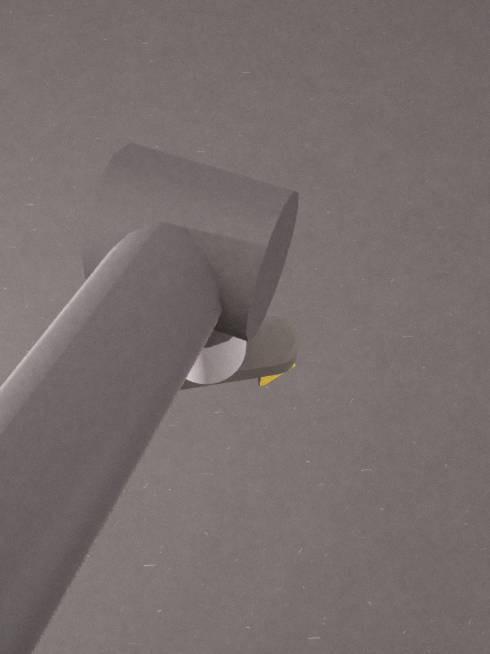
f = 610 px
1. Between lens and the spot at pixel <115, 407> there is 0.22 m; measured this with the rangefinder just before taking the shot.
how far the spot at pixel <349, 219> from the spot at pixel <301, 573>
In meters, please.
0.52
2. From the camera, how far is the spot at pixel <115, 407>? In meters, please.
0.22
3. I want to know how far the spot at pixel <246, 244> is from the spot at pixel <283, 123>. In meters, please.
0.82
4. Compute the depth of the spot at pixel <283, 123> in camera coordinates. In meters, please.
1.03
